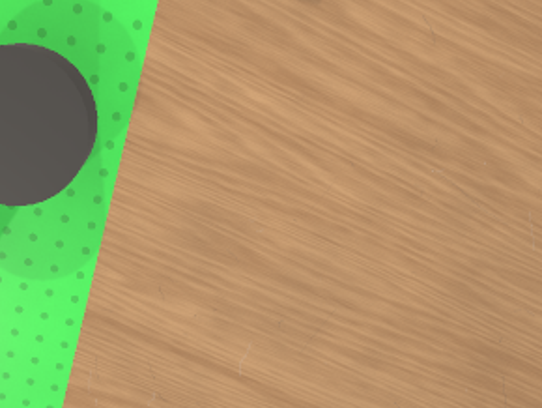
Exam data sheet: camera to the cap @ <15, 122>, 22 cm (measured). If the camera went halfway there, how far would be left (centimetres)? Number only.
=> 11
